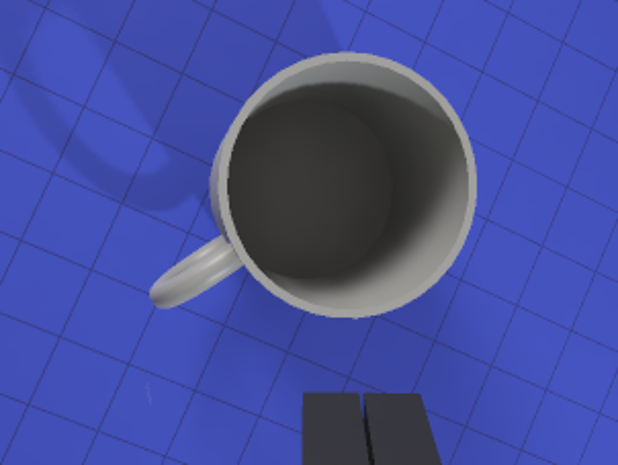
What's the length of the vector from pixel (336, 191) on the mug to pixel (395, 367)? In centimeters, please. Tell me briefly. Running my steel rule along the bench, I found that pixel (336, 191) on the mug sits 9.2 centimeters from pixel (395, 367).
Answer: Between pixel (336, 191) on the mug and pixel (395, 367), the distance is 9.2 centimeters.
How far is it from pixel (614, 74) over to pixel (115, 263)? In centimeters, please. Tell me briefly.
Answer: Measured in 3D, the distance from pixel (614, 74) to pixel (115, 263) is 26.8 centimeters.
